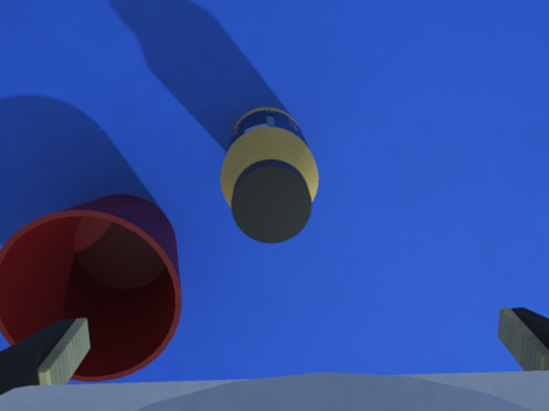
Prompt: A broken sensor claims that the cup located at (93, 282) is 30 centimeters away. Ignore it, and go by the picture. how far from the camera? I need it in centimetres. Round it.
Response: 36 centimeters, roughly.

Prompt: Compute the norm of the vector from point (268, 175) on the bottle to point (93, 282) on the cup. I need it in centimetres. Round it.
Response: Around 19 centimeters.

